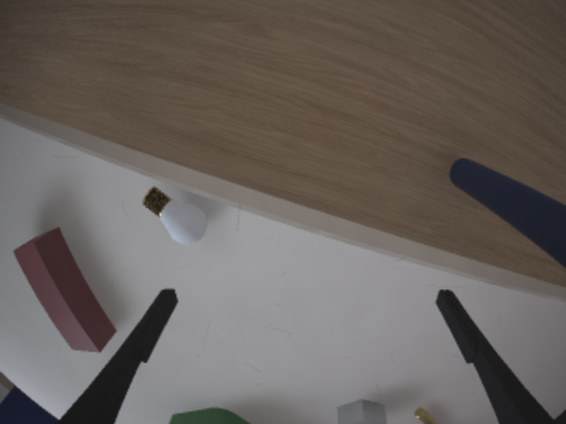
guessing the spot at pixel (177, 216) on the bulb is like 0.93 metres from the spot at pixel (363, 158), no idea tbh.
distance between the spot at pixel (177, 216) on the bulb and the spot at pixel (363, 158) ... 0.685 metres
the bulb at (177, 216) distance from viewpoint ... 0.132 metres
